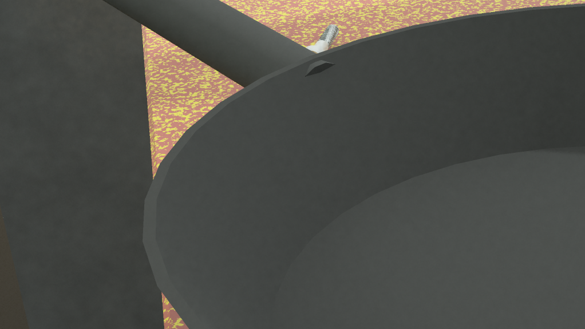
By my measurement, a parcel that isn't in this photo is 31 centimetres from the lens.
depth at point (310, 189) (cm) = 33.3
